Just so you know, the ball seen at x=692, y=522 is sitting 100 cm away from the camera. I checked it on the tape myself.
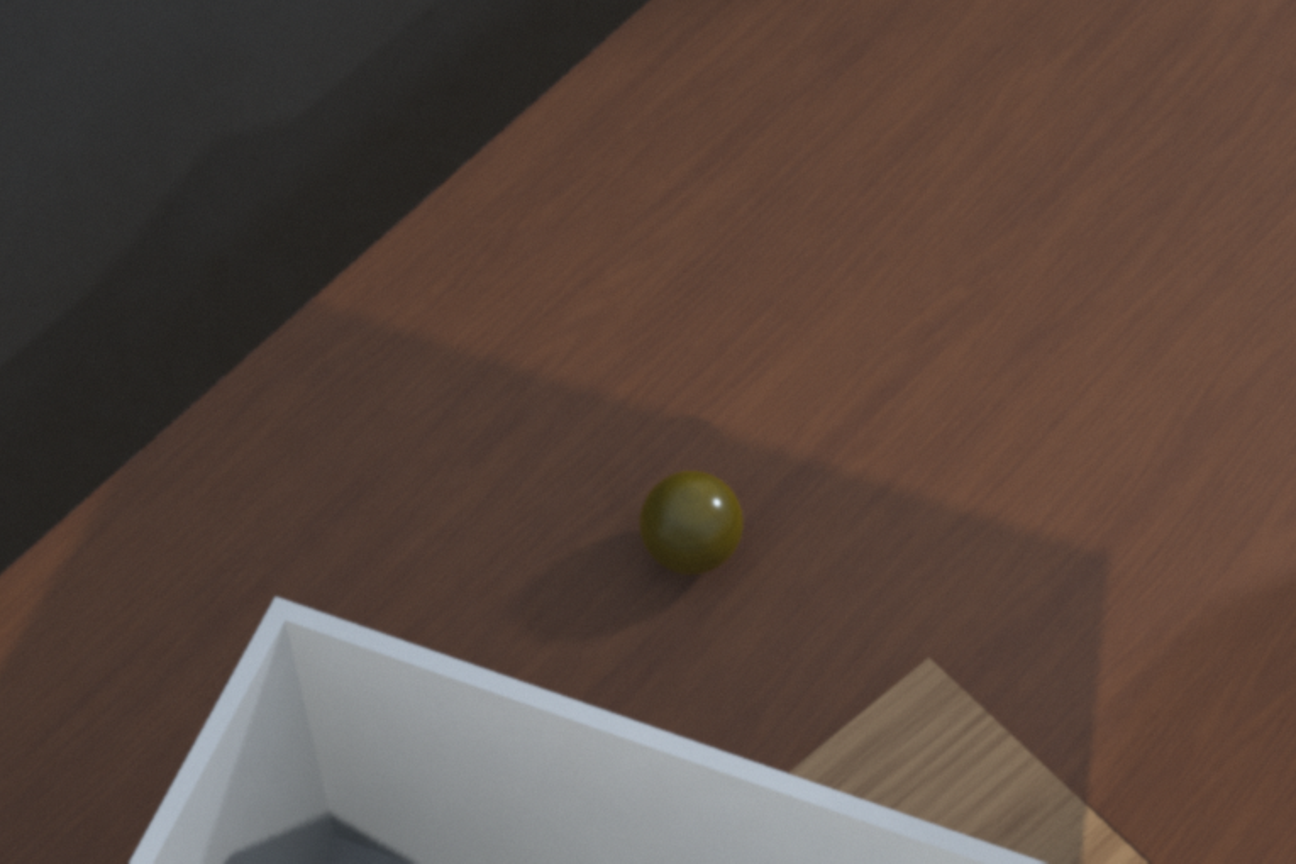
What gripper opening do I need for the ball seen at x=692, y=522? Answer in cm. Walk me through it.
Distance from the camera ≈ 100.0 cm, as given
Endpoints: (641, 522), (741, 522)
Size in the image = 741 − 641 = 100 px
Focal length ≈ 2850 px
Physical size = distance from the camera × size in the image ÷ focal length = 100.0 × 100 ÷ 2850 = 3.5 cm
